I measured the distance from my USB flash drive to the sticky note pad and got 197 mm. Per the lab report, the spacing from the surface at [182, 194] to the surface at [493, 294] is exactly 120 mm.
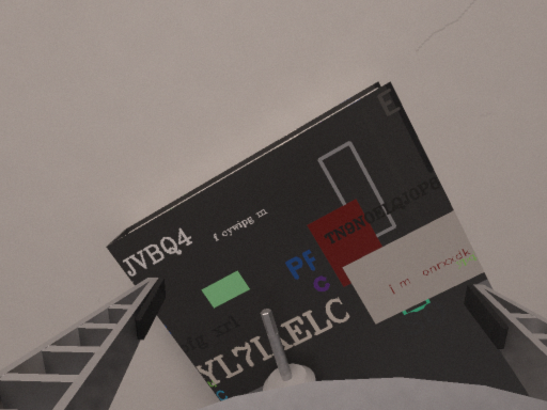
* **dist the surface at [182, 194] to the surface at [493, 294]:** 120 mm
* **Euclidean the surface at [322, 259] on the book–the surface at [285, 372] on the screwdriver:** 45 mm
